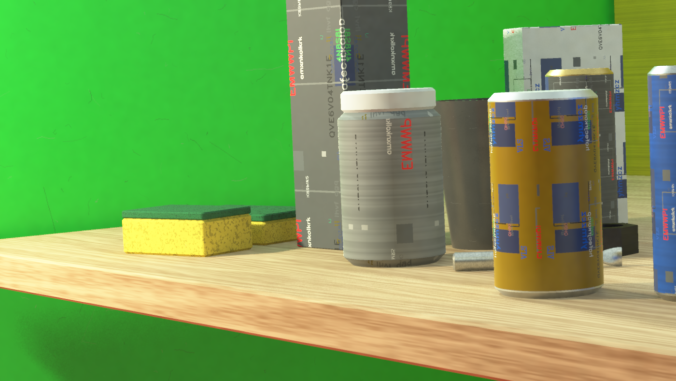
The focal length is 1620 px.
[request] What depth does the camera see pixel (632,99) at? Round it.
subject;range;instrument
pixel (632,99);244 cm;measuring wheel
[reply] 244 cm
